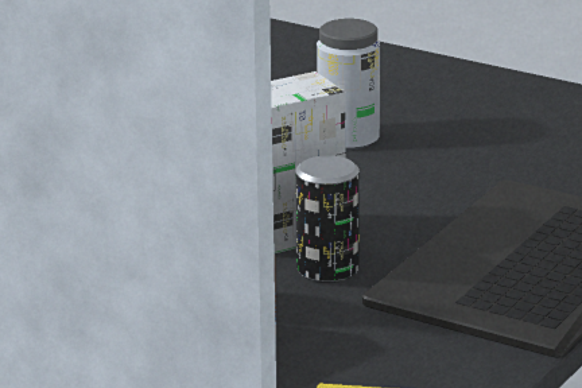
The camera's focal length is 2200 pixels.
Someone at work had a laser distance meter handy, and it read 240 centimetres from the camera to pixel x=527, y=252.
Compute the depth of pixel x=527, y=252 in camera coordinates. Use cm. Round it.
240 centimetres.

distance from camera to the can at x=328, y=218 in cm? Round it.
233 centimetres.

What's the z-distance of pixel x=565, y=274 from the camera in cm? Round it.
235 centimetres.

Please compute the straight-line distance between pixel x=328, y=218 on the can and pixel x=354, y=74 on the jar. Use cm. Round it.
35 centimetres.

